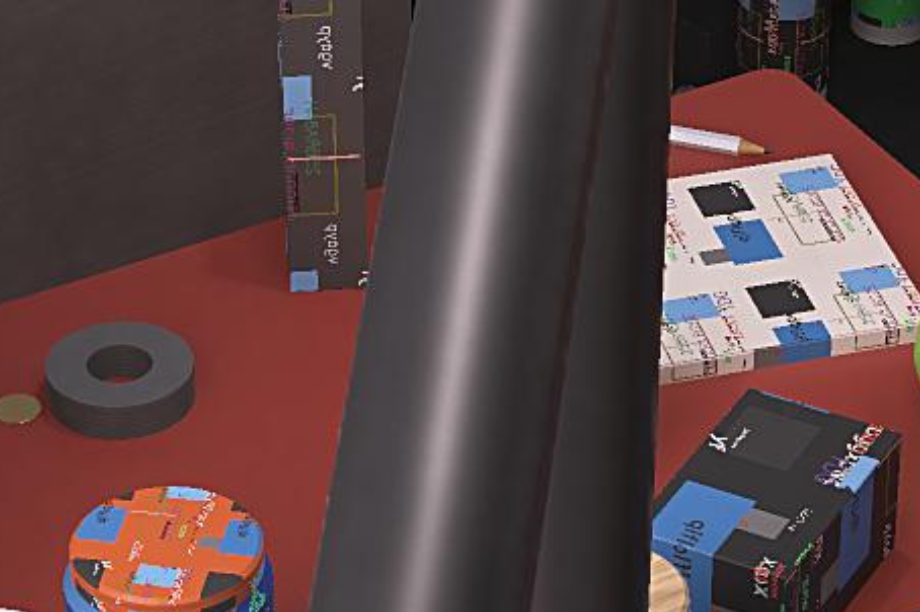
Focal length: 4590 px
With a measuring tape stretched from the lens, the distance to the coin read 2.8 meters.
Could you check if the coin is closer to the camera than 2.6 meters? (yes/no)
no
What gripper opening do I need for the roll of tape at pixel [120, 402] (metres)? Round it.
0.1 meters
